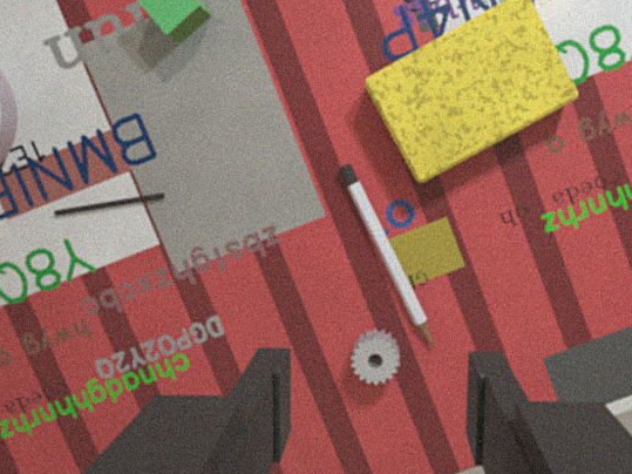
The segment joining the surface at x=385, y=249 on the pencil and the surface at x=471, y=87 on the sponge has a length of 0.11 m.
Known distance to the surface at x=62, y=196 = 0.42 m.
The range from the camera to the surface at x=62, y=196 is 0.42 m.
